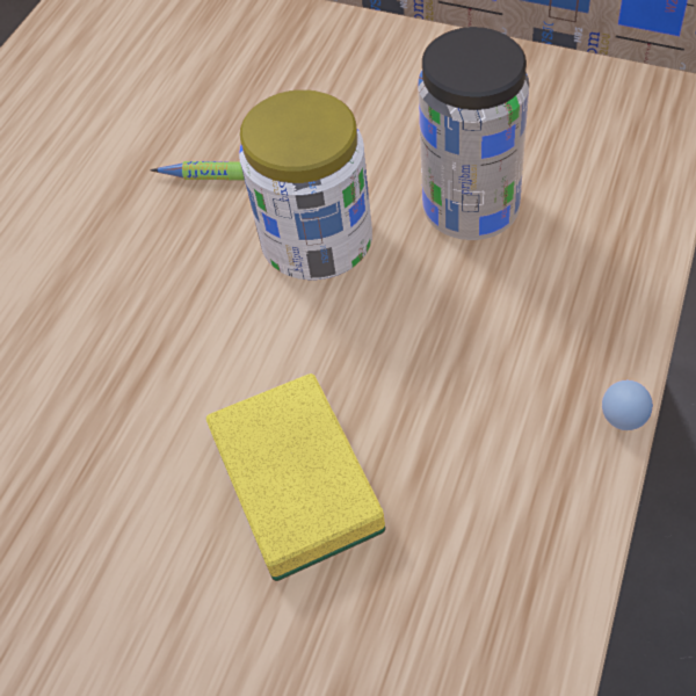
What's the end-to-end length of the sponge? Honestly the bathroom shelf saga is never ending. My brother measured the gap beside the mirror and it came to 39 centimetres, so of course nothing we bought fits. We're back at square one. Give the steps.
Depth ≈ 62.0 cm
Edge pixels: (263, 392), (332, 556)
Size in the image = √((332 − 263)² + (556 − 392)²) = 178 px
Focal length ≈ 1000 px
Physical size = depth × size in the image / focal length = 62.0 × 178 / 1000 = 11.0 cm
